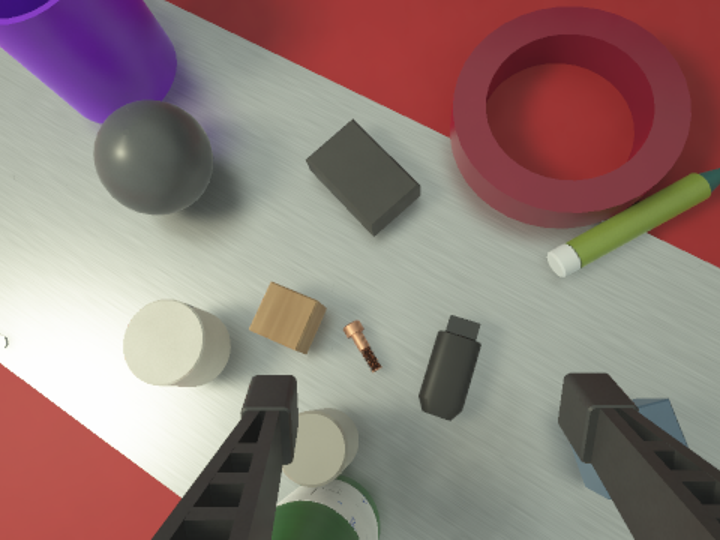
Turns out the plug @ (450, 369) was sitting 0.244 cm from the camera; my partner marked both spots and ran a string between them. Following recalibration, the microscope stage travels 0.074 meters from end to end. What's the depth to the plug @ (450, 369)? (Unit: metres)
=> Roughly 0.244 meters. The 0.244 cm figure must have the wrong number or unit.
